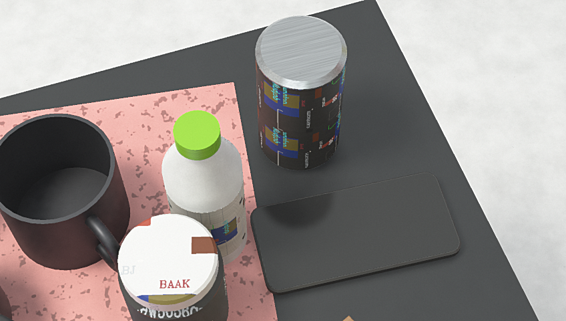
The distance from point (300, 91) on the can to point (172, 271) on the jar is 15 centimeters.
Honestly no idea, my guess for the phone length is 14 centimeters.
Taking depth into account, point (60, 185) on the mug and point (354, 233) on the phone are 24 centimeters apart.
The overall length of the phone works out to 15 centimeters.
